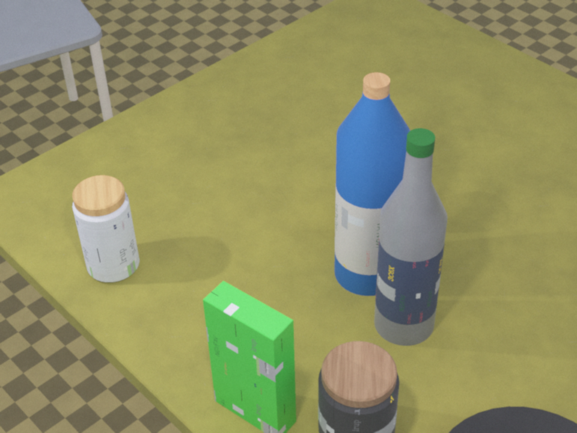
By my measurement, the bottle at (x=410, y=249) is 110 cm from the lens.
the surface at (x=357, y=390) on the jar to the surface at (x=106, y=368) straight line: 142.5 cm
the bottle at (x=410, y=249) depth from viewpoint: 110 cm
